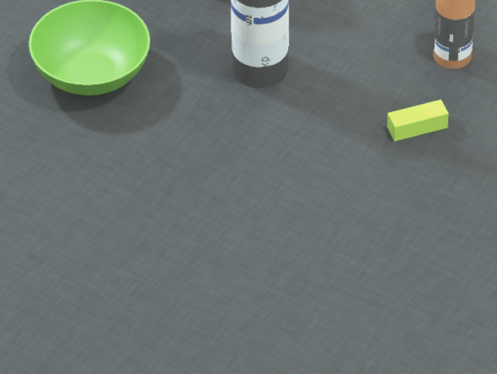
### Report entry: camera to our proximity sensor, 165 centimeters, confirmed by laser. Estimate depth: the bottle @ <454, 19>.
~425 centimeters

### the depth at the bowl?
~432 centimeters

